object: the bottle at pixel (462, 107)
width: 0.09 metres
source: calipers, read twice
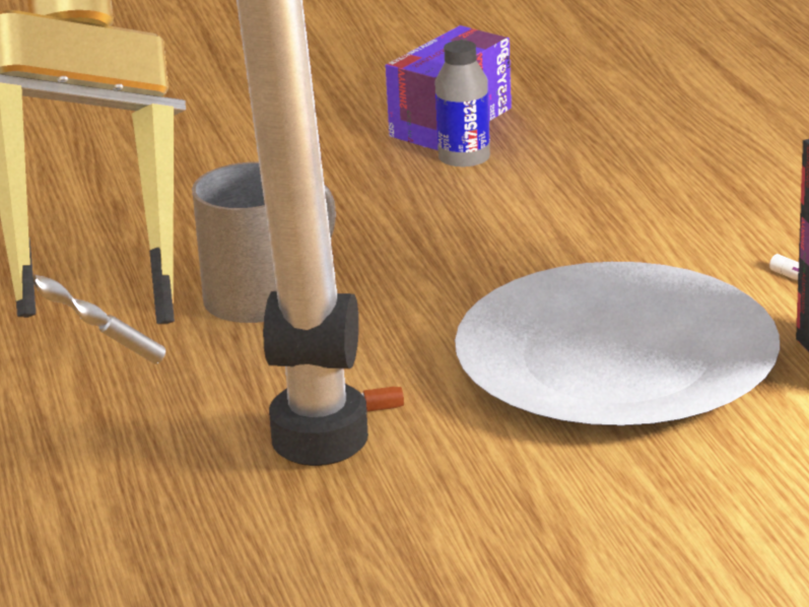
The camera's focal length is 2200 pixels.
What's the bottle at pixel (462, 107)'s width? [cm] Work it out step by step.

Real size = 9.0 cm (as stated)
No estimate is needed, so the answer is 9.0 cm.
